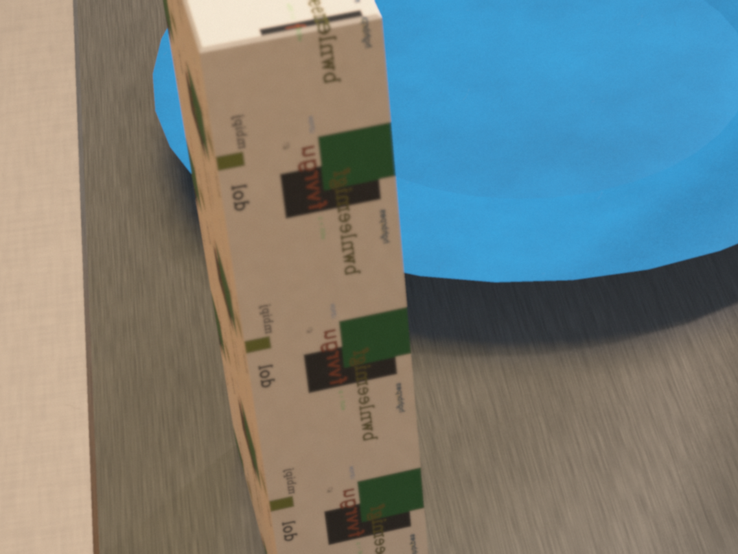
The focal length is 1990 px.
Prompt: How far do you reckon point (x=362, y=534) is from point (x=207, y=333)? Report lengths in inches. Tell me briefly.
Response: The vector from point (x=362, y=534) to point (x=207, y=333) has a length of 5.6 inches.

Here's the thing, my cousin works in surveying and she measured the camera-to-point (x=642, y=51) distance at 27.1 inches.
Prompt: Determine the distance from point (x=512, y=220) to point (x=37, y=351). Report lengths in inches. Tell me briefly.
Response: The distance from point (x=512, y=220) to point (x=37, y=351) is 55.4 inches.

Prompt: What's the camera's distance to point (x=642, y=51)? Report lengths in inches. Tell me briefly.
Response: In camera coordinates, point (x=642, y=51) has a depth of 27.1 inches.

